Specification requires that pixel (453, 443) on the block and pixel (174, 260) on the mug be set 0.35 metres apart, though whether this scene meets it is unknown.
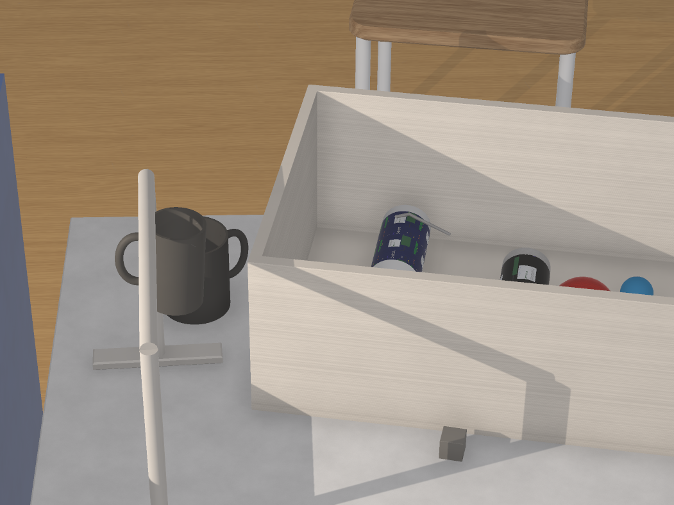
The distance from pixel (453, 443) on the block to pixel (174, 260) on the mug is 0.39 metres.
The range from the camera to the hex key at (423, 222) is 2.42 metres.
